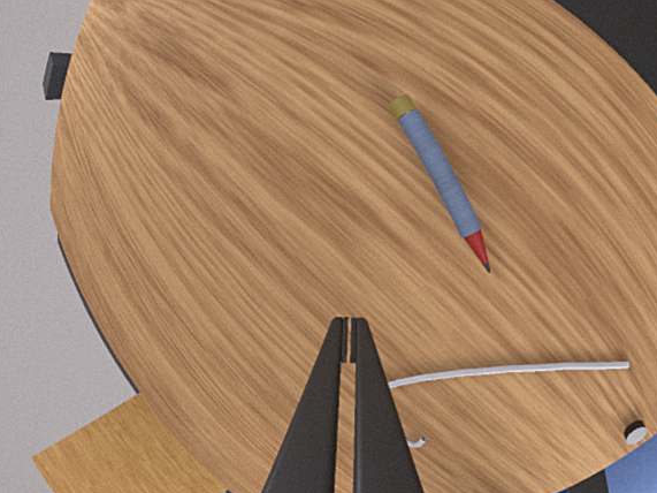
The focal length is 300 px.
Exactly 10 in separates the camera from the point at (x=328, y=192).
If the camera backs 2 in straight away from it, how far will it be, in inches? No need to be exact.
12

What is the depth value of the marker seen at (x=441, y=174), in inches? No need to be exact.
8

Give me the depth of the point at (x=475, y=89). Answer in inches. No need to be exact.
7

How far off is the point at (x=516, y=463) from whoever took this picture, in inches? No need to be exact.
9

